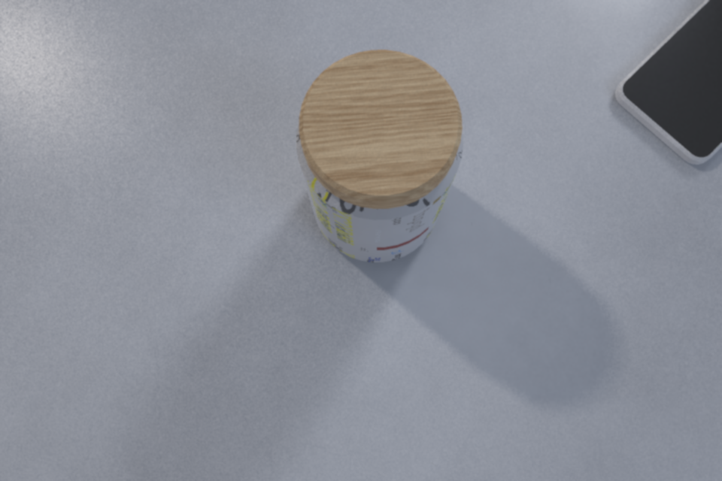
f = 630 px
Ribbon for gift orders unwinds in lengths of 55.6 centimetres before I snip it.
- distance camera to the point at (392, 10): 41.3 centimetres
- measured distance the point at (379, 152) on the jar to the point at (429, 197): 3.2 centimetres
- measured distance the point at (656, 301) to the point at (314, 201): 21.2 centimetres
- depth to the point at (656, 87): 39 centimetres
